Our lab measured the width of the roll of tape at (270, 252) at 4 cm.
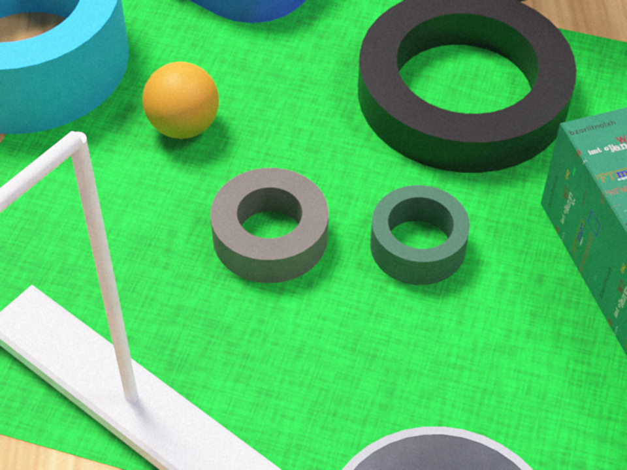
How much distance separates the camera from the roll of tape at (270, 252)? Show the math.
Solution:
Real size ≈ 4.0 cm (from the question)
Endpoints: (211, 225), (328, 225)
Apparent size = 328 - 211 = 117 px
Focal length ≈ 1230 px
Distance = focal length × real size / apparent size = 1230 × 4.0 / 117 = 42.1 cm
